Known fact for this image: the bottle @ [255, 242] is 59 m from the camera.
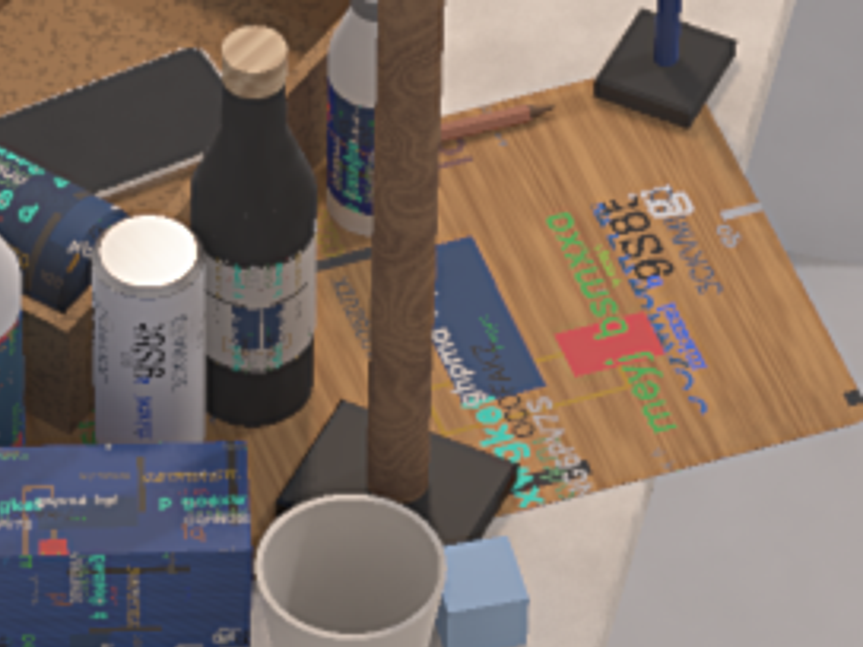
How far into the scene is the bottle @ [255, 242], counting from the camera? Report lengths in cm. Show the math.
59 m can't be right, so I'll go by the picture.
Real size ≈ 5.8 cm
Endpoints: (191, 226), (315, 226)
Apparent size = 315 - 191 = 124 px
Focal length ≈ 7190 px
Depth = focal length * real size / apparent size = 7190 * 5.8 / 124 = 336.3 cm
